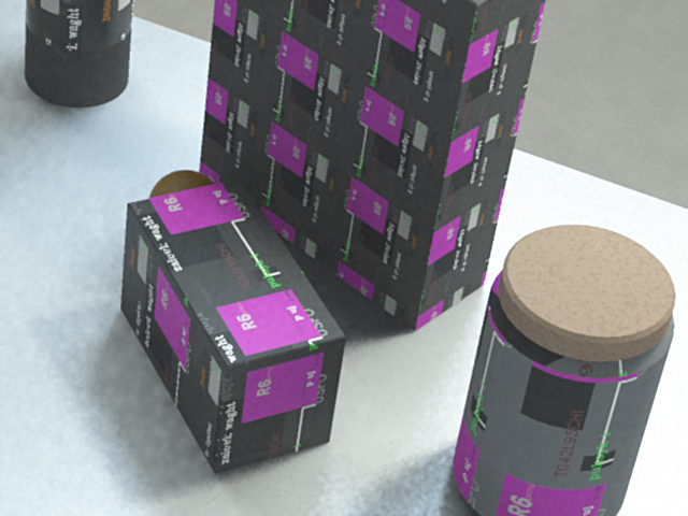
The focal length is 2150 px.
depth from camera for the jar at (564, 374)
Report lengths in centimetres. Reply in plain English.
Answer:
Roughly 94.1 cm.
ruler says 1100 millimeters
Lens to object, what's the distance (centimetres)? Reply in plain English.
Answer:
Depth: 110 cm.
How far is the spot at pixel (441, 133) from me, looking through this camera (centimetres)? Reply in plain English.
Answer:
121.1 cm.
